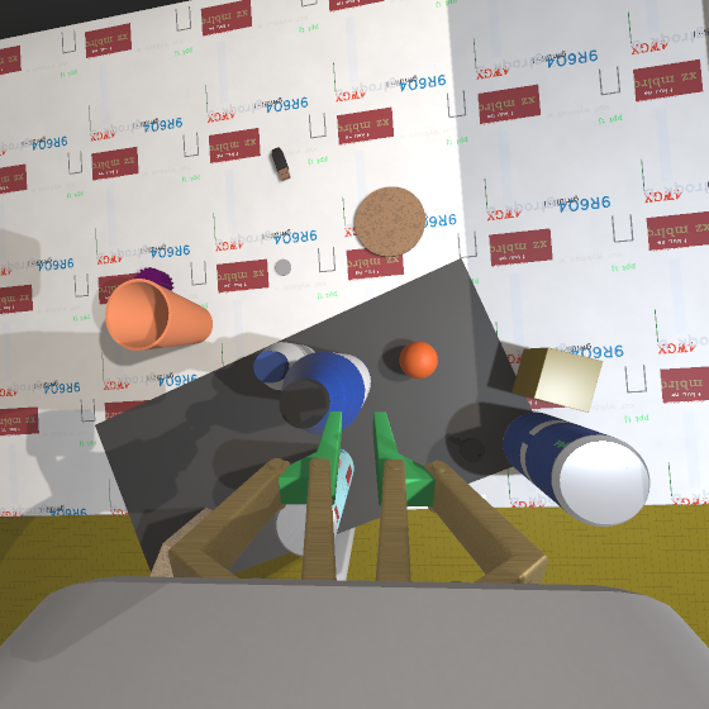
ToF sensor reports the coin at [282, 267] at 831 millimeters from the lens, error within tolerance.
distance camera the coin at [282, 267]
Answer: 831 millimeters
